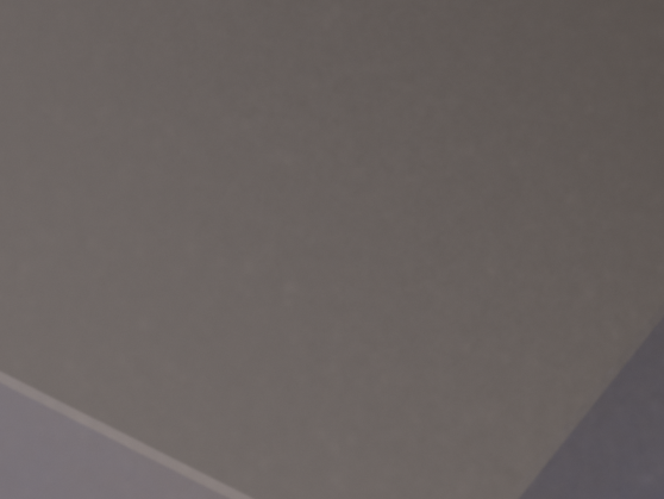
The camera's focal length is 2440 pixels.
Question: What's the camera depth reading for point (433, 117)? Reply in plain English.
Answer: The camera is separated from point (433, 117) by 31.4 centimetres.

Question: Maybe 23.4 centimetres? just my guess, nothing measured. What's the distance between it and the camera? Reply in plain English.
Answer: In camera coordinates, point (433, 117) has a depth of 31.4 centimetres.

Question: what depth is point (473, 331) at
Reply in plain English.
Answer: The camera sees point (473, 331) at a depth of 28.4 centimetres.

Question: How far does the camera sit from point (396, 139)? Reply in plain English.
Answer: The range from the camera to point (396, 139) is 31 centimetres.

